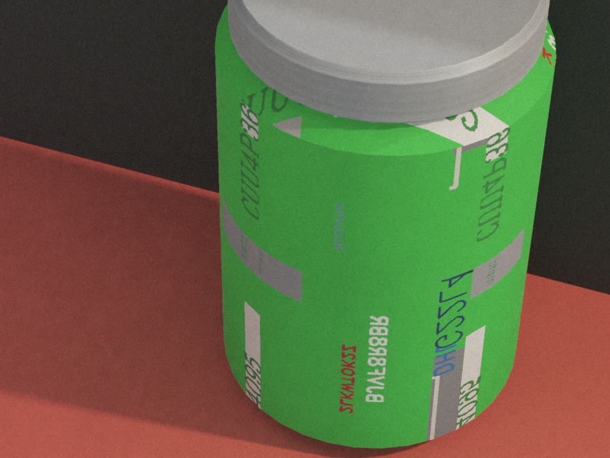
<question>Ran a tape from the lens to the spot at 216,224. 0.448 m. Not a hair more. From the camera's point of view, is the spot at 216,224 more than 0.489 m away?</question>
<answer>No.</answer>
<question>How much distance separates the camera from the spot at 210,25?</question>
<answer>0.419 m.</answer>
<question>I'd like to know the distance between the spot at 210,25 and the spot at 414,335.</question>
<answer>0.096 m.</answer>
